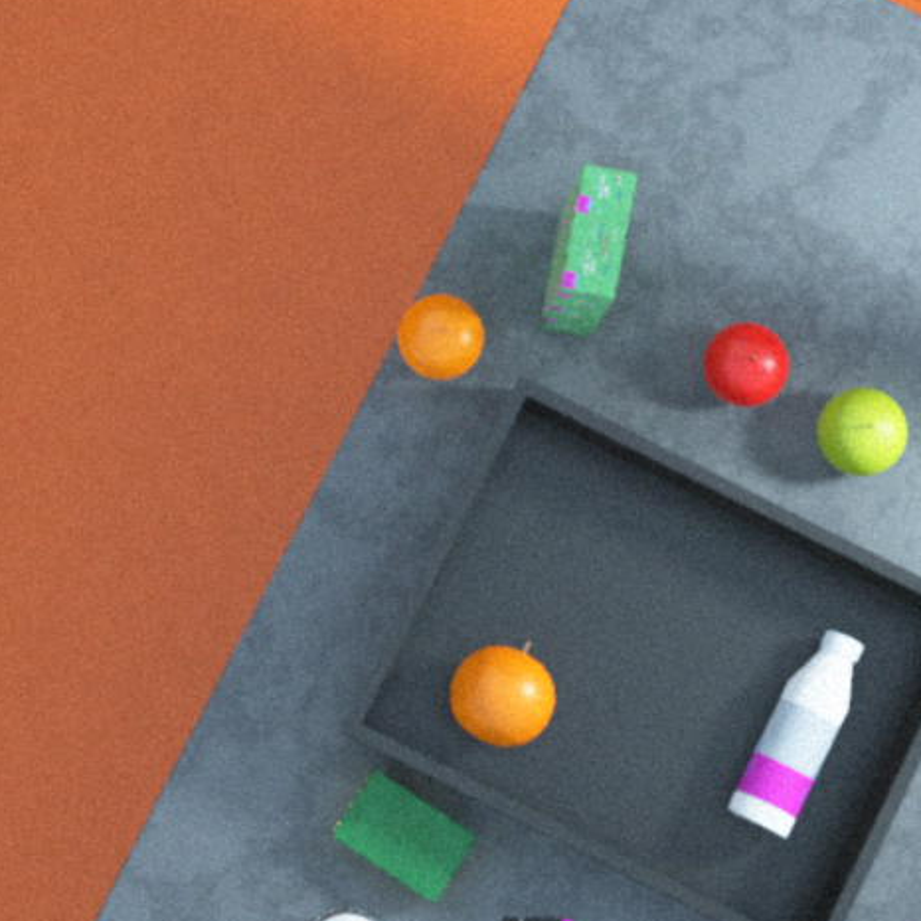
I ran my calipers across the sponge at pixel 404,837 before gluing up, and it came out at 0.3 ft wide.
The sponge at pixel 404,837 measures 0.3 ft across.
